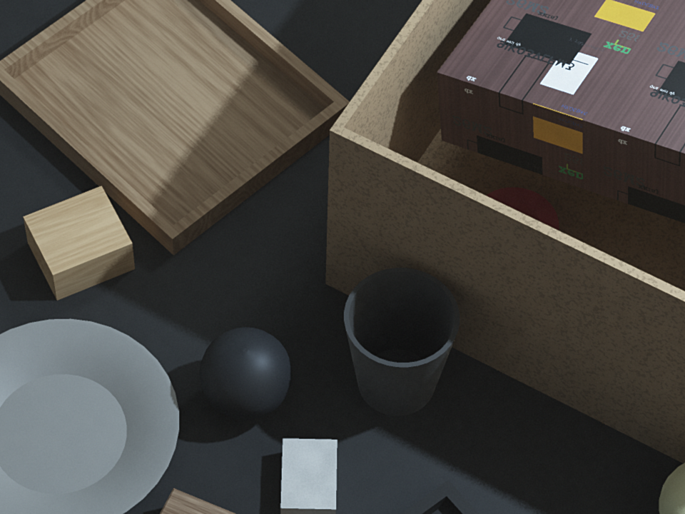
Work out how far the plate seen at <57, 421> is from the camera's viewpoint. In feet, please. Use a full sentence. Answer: The plate seen at <57, 421> sits 4.7 ft from the camera.
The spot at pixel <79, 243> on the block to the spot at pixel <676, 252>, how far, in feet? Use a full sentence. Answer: A straight line from the spot at pixel <79, 243> on the block to the spot at pixel <676, 252> would be 1.3 ft long.
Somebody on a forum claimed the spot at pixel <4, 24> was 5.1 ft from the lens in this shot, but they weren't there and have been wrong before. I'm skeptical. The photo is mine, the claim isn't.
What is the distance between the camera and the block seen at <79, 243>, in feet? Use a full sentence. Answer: The depth at the block seen at <79, 243> is 4.8 ft.
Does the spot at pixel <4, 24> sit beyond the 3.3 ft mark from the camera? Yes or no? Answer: yes
